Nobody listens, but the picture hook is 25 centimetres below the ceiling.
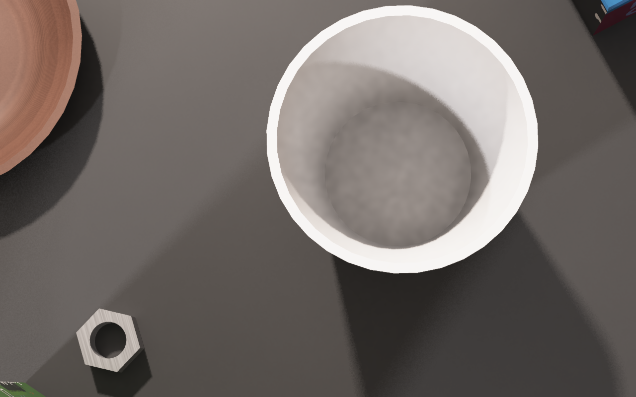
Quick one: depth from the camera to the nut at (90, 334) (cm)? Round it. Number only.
55
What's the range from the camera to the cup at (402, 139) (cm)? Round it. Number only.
56
